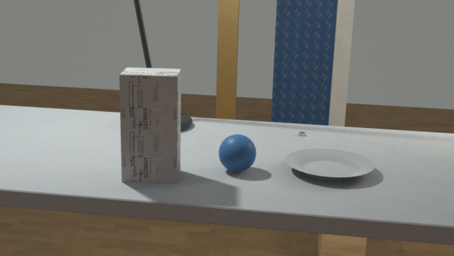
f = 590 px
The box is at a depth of 96 cm.
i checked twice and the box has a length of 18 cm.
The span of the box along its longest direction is 18 cm.
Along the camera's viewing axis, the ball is 97 cm out.
